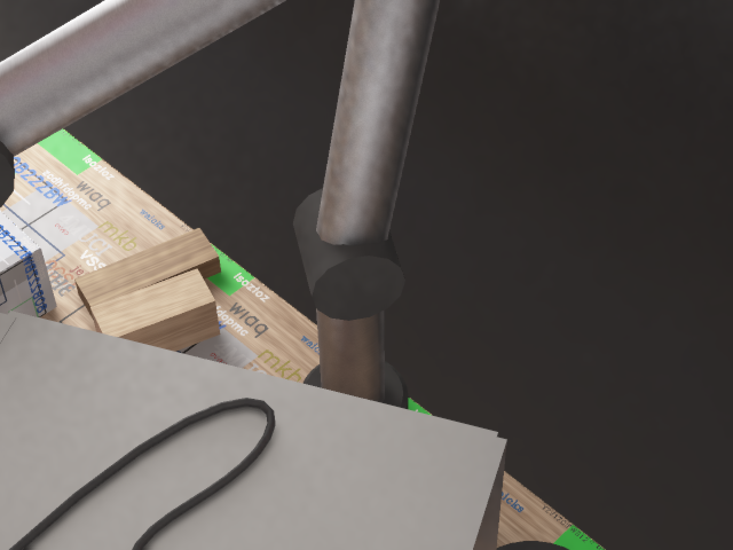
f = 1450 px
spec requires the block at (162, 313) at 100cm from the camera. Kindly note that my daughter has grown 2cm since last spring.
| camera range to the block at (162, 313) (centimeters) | 117 |
